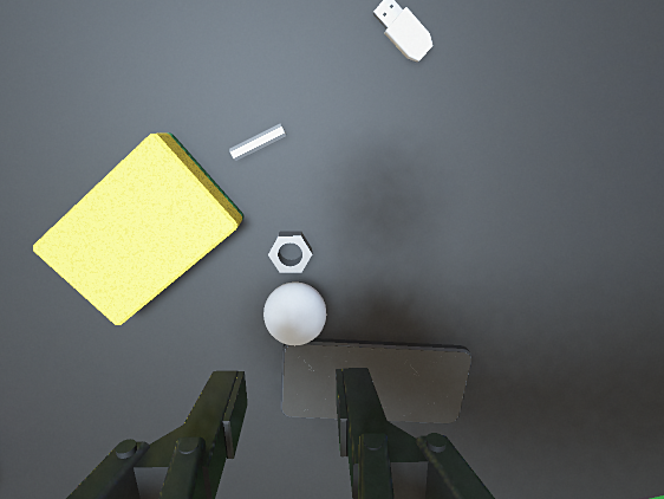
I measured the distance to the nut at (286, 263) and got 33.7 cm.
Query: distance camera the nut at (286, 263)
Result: 33.7 cm
